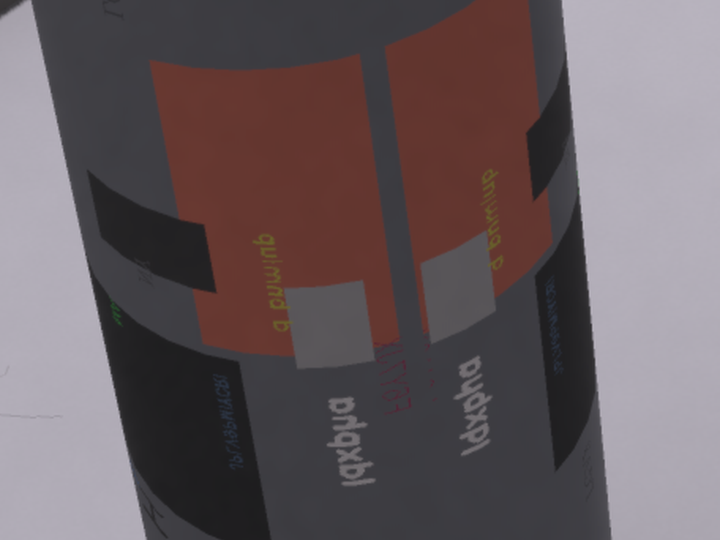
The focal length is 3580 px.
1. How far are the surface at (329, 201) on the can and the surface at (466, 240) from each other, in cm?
1.7cm.
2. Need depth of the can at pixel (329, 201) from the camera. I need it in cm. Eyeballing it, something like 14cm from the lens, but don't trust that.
34.7cm.
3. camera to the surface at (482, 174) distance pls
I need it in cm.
35.3cm.
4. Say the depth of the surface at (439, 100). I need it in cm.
34.4cm.
